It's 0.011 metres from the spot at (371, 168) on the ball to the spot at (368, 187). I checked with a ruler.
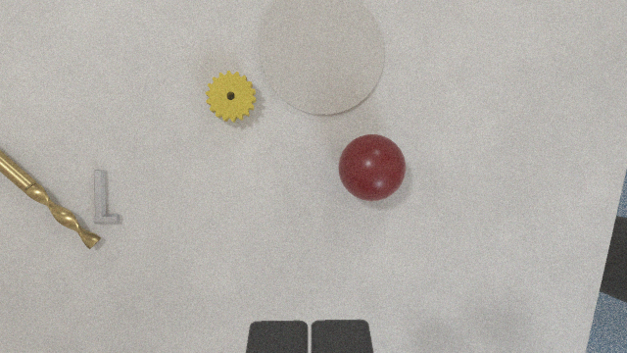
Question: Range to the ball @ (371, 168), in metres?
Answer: about 0.245 metres

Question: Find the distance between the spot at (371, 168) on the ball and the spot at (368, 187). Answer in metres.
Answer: 0.011 metres

